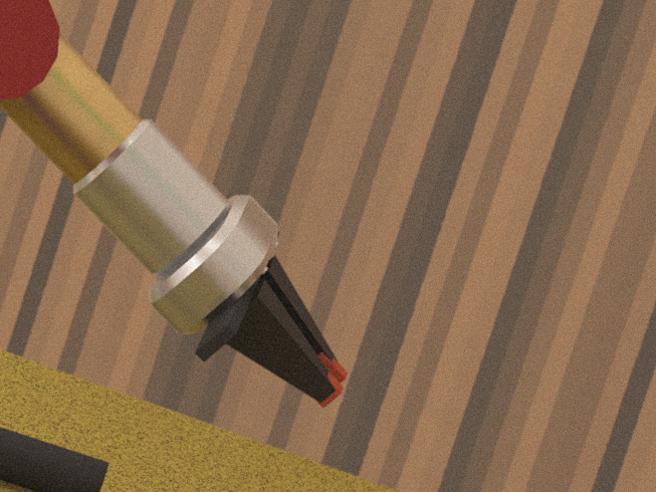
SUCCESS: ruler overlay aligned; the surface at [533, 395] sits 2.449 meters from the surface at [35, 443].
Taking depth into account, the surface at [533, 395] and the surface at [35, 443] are 2.449 meters apart.
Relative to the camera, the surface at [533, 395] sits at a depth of 3.627 meters.
